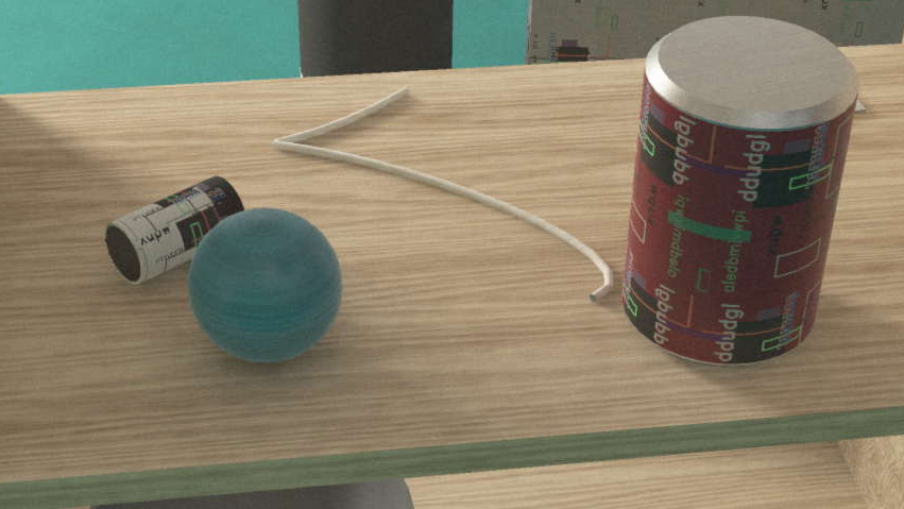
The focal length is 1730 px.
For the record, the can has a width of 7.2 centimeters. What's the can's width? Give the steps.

Physical size ≈ 7.2 cm (your figure)
Answer: 7.2 cm
